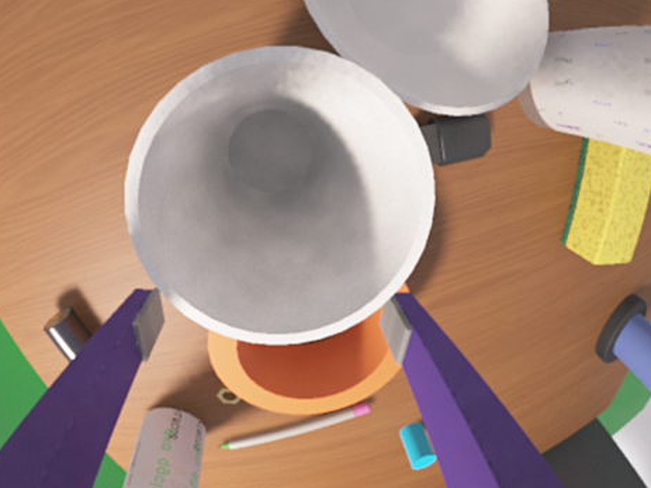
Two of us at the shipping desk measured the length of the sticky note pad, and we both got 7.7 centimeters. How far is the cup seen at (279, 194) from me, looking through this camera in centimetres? 16.3
